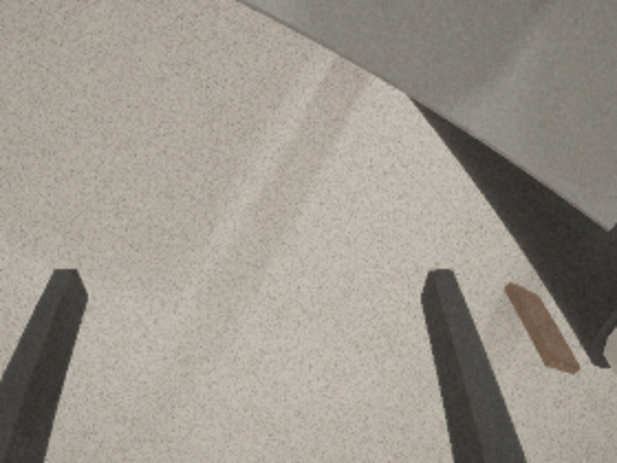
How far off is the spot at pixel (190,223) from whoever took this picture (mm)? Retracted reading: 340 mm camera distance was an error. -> The range from the camera to the spot at pixel (190,223) is 1248 mm.
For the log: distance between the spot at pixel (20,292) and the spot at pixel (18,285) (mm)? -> The straight-line distance between the spot at pixel (20,292) and the spot at pixel (18,285) is 30 mm.
